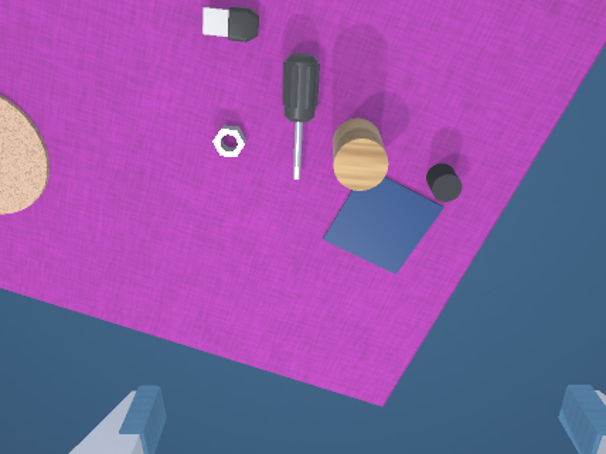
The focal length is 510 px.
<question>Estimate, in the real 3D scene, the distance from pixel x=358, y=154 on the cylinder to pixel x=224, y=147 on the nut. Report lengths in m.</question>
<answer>0.103</answer>
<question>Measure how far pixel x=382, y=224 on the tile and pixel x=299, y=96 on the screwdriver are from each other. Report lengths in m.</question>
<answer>0.118</answer>
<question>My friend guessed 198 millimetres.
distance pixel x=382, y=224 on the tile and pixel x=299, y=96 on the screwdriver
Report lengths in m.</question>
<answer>0.118</answer>
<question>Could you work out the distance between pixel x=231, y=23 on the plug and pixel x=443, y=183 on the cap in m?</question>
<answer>0.173</answer>
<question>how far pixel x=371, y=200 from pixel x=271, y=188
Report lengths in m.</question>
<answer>0.075</answer>
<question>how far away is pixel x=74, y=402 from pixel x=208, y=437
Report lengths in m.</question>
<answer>0.483</answer>
